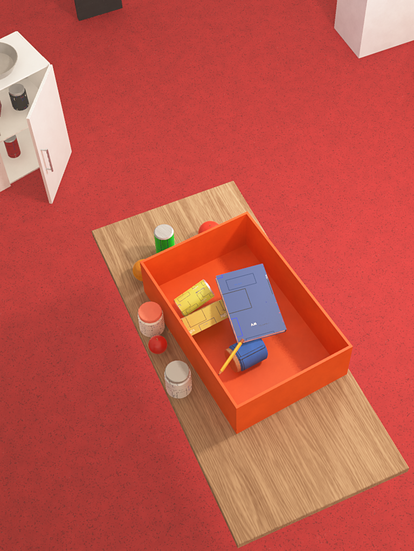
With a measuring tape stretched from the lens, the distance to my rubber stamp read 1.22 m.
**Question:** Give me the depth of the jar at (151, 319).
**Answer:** 2.75 m.

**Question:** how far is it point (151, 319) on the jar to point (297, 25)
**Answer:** Approximately 2.81 m.

